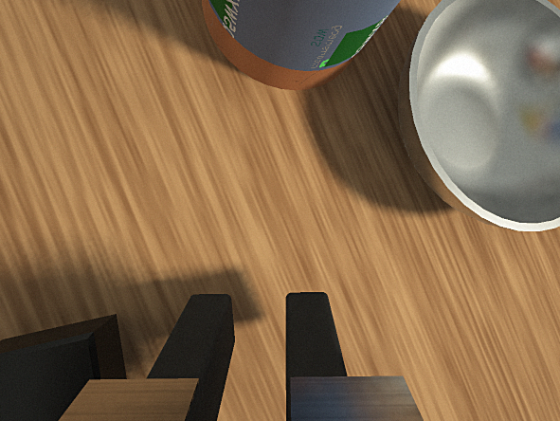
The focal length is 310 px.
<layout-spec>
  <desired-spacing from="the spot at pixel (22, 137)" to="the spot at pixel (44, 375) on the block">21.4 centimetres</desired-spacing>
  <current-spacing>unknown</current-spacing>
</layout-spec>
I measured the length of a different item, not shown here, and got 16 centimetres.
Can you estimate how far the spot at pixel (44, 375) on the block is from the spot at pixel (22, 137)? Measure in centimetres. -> 7.7
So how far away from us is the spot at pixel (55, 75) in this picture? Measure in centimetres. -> 10.9
